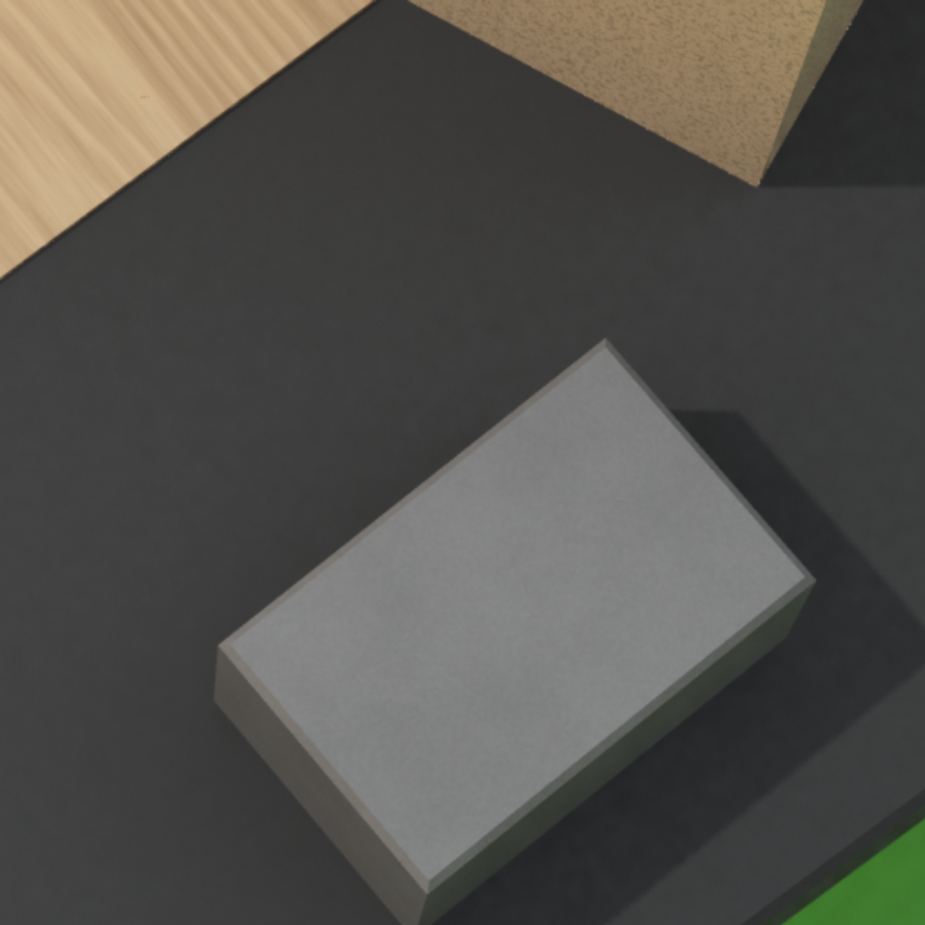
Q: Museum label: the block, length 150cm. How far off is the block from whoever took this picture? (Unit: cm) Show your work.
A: 150cm can't be right, so I'll go by the picture.
Real size ≈ 8.4 cm
Edge pixels: (301, 803), (717, 467)
Apparent size = √((717 − 301)² + (803 − 467)²) = 535 px
Focal length ≈ 5400 px
Depth = focal length × real size ÷ apparent size = 5400 × 8.4 ÷ 535 = 84.8 cm
